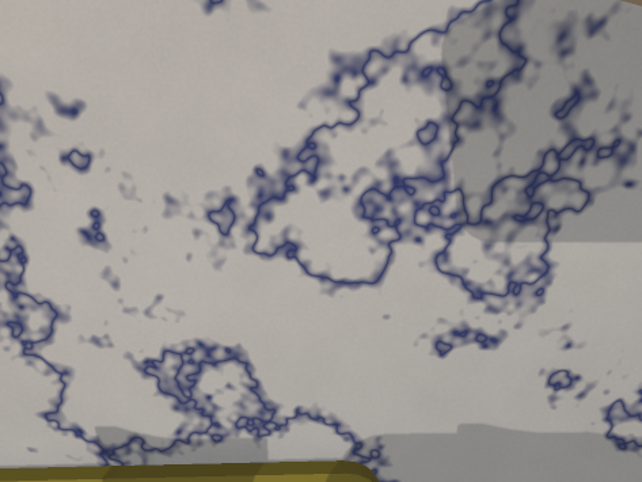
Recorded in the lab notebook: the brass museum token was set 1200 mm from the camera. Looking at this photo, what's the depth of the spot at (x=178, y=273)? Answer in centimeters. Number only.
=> 12.3
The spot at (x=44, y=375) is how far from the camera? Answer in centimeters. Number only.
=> 12.9
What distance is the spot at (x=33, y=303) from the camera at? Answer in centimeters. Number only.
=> 12.3
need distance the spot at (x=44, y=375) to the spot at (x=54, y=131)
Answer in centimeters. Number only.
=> 6.4
